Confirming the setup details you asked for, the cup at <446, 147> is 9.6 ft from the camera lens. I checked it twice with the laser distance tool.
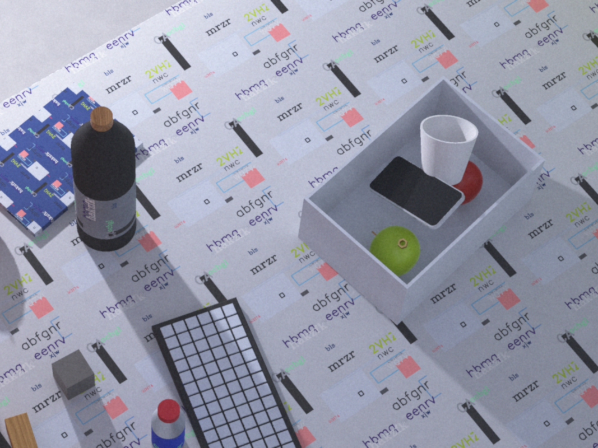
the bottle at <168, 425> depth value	9 ft
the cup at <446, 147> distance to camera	9.6 ft
